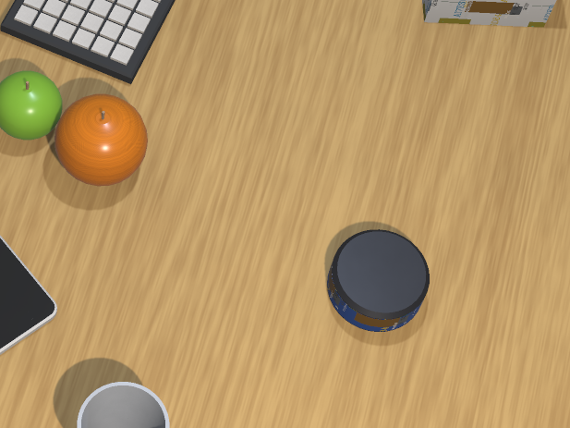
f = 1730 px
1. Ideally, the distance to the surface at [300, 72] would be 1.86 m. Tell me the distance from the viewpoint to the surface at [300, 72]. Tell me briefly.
Estimated at 1.6 m.
